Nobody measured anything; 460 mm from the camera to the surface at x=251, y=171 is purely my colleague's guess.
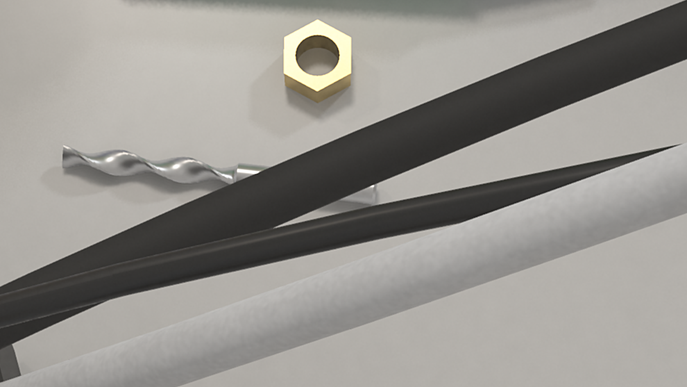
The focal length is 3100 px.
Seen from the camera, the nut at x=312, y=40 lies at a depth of 602 mm.
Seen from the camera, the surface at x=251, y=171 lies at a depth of 592 mm.
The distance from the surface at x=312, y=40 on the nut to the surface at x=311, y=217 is 35 mm.
